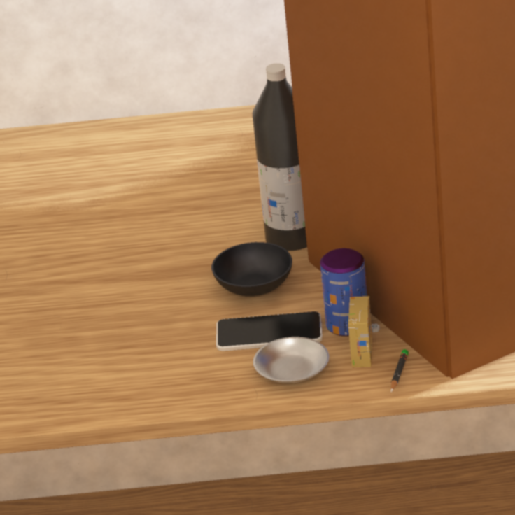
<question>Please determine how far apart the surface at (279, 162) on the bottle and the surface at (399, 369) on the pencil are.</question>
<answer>43 centimeters</answer>
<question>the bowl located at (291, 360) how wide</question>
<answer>11 centimeters</answer>
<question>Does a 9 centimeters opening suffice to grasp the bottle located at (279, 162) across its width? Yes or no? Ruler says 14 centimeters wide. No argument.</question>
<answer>No</answer>
